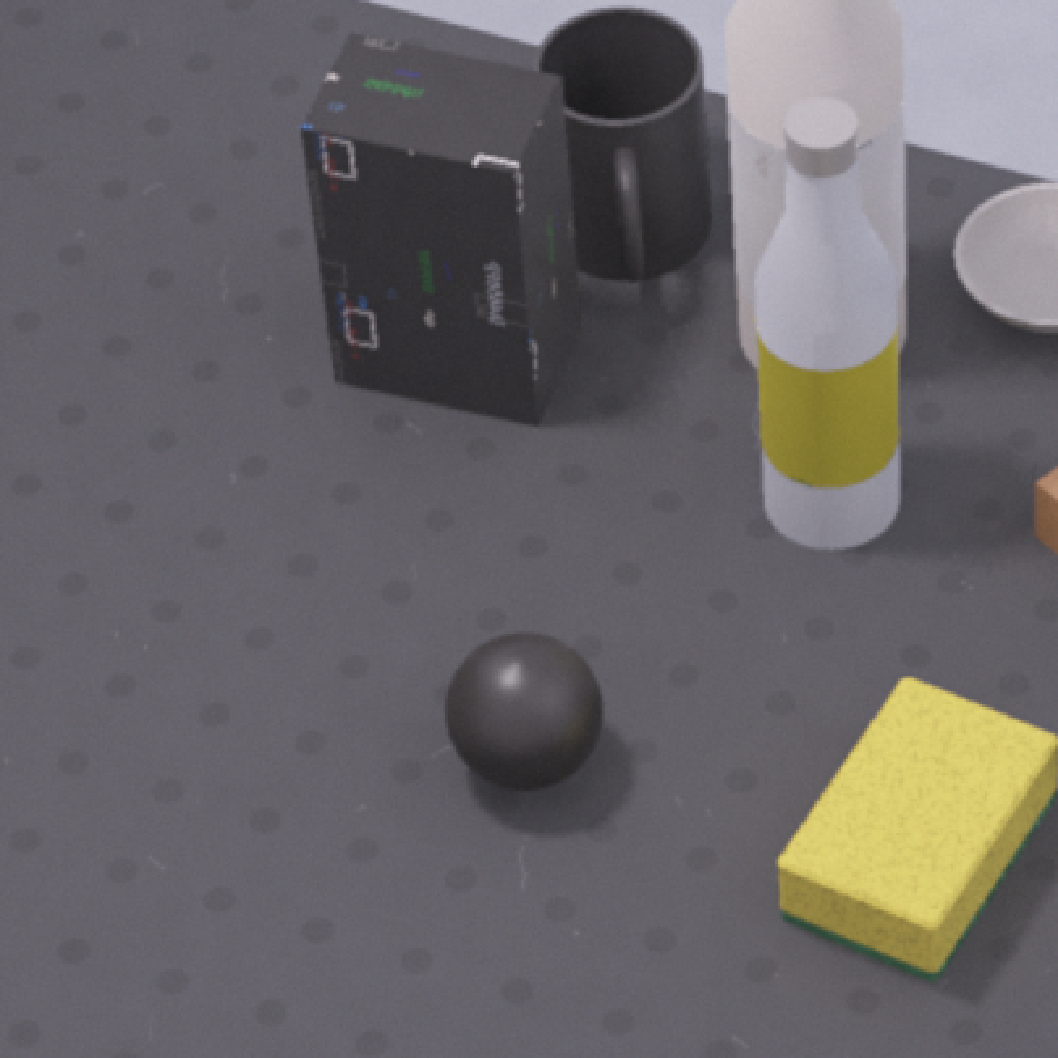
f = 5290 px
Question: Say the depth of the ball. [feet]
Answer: approximately 7.2 feet

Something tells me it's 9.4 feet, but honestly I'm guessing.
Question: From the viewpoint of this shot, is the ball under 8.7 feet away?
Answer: yes

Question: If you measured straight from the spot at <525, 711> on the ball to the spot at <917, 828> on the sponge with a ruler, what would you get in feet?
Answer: approximately 0.6 feet

